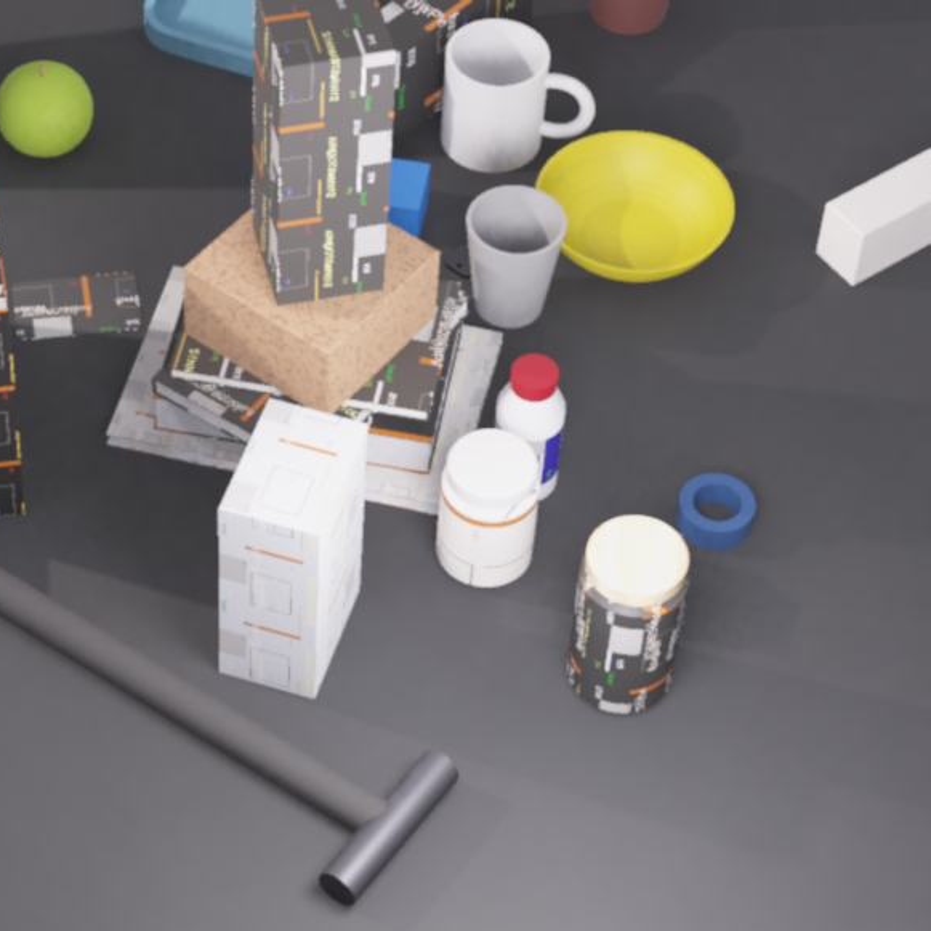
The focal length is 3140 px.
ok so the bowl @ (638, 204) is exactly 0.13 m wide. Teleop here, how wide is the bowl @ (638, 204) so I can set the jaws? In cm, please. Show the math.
Physical span = 13.0 cm (from the question)
No estimate is needed, so the answer is 13.0 cm.
